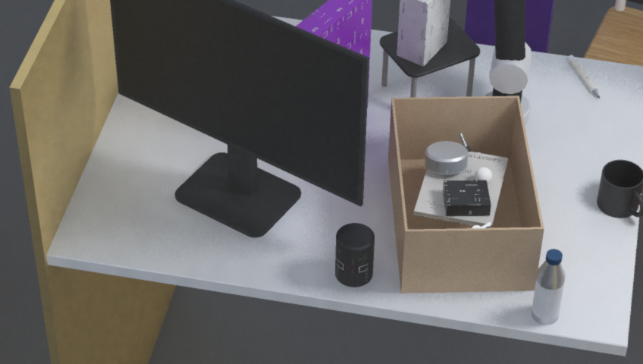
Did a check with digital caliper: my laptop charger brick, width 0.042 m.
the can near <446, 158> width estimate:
0.08 m.
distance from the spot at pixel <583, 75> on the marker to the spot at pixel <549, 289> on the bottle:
0.74 m.
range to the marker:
3.71 m.
